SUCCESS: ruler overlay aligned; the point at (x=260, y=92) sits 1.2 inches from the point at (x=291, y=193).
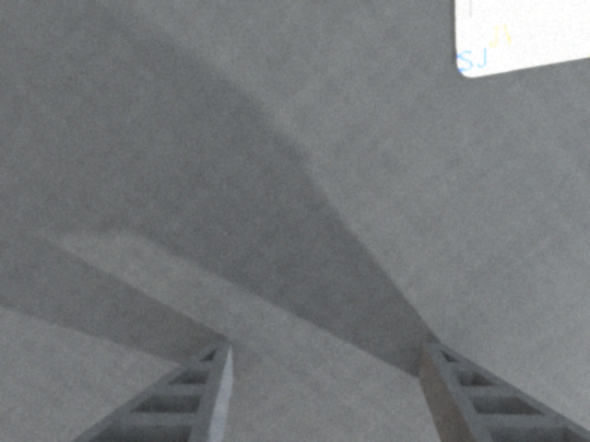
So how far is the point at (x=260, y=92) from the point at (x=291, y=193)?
1.2 inches
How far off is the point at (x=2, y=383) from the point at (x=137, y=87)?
approx. 4.8 inches
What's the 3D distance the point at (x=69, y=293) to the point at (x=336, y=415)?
approx. 4.1 inches
